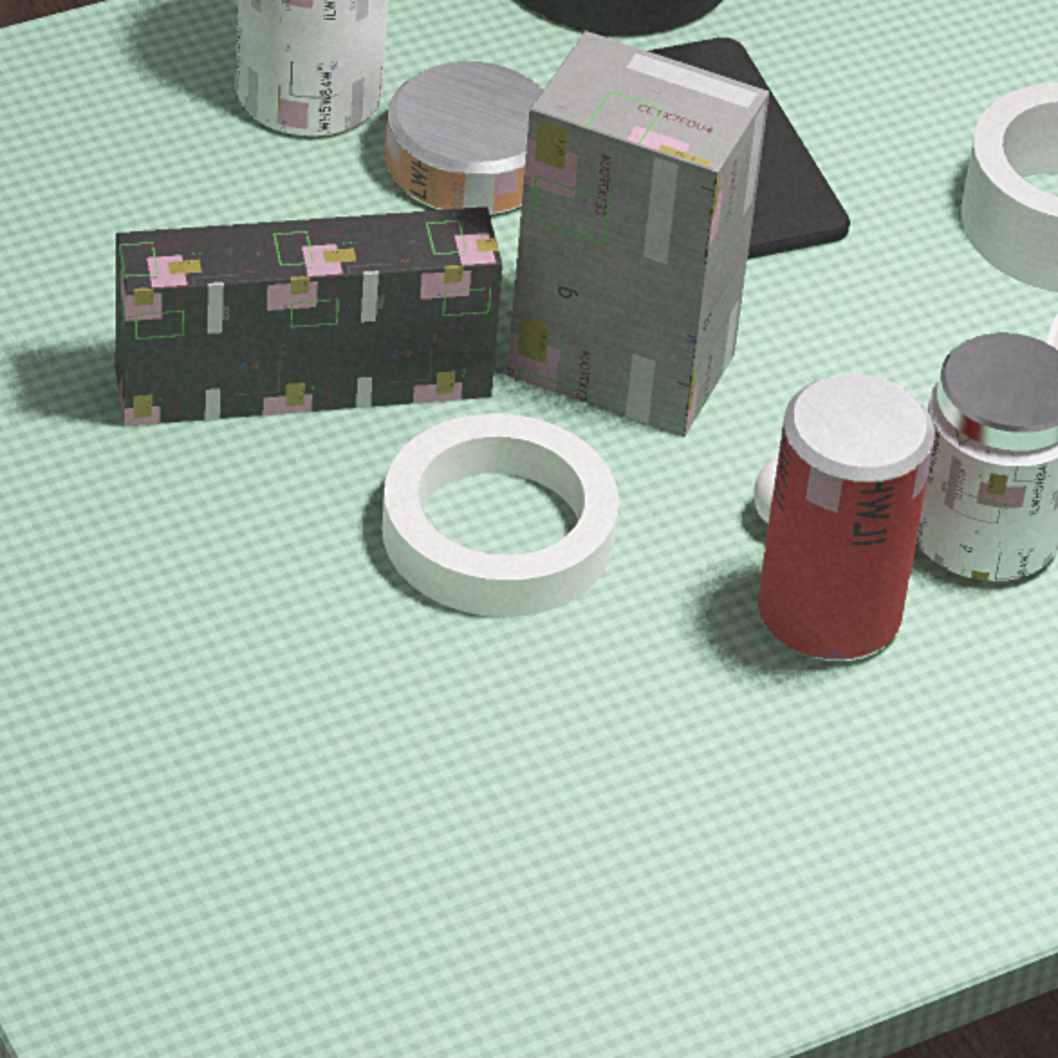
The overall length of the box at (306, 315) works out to 0.18 m.
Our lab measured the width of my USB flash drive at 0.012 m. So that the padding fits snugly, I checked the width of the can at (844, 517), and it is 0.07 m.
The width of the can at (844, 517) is 0.07 m.
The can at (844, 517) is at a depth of 2.12 m.
